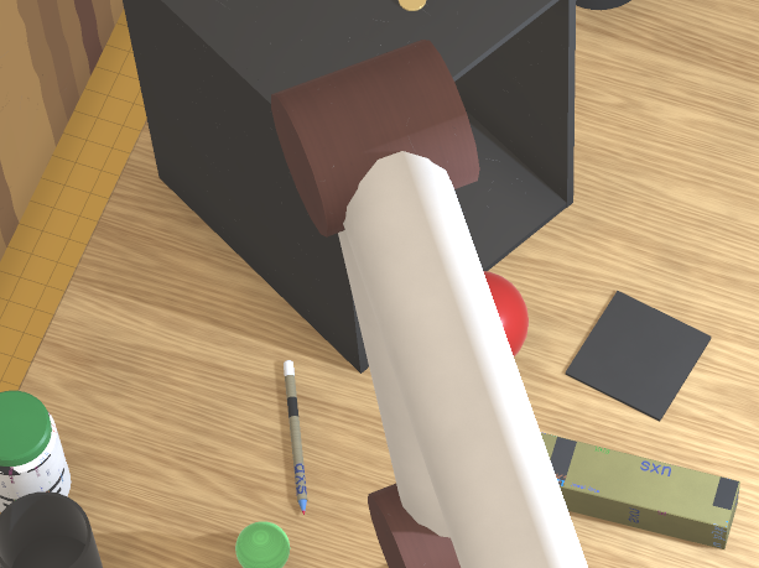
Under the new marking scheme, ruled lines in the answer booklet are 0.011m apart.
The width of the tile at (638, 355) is 0.1m.
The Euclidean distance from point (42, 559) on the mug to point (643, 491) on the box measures 0.5m.
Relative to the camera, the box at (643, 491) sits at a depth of 2.6m.
